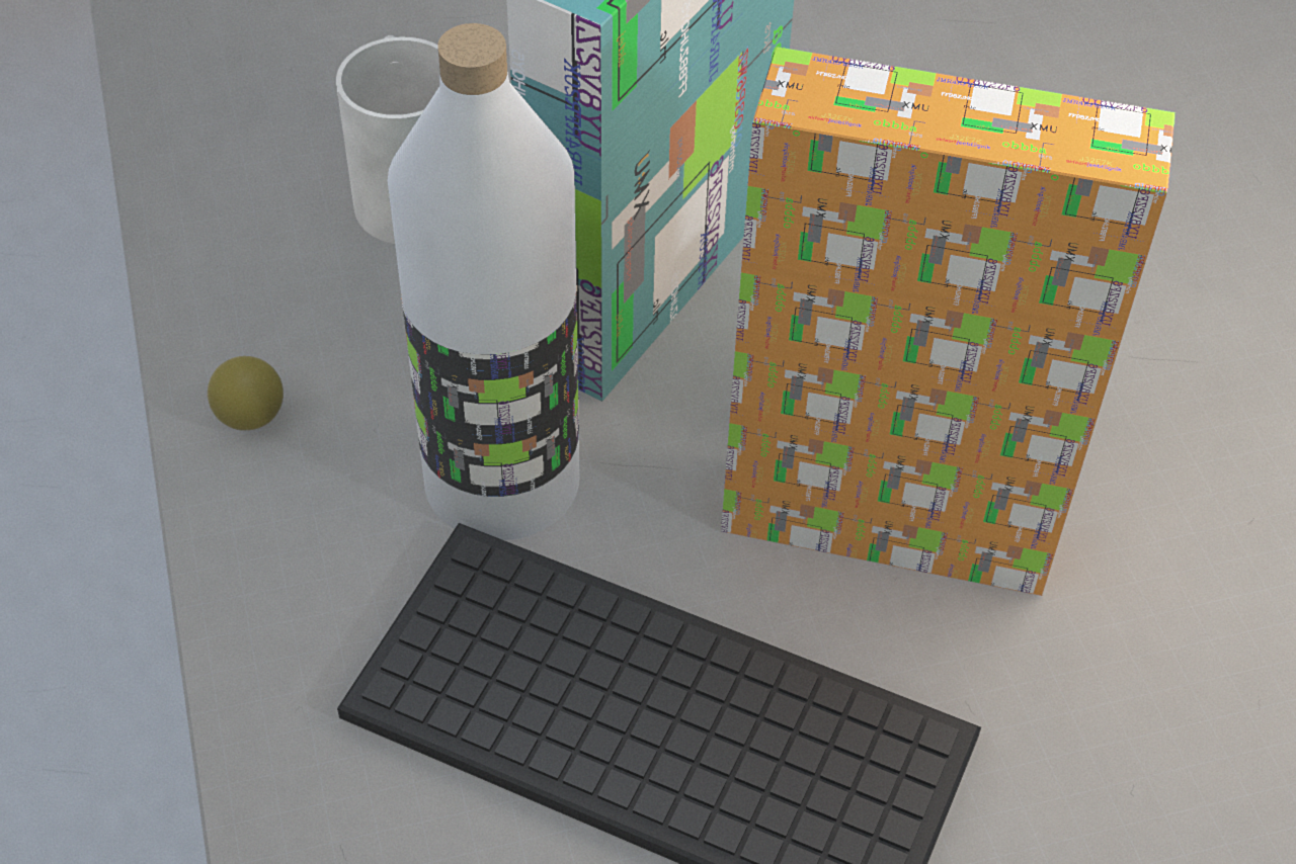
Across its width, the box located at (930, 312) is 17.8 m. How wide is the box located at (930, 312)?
17.8 m can't be right. It looks like about 17.8 cm.

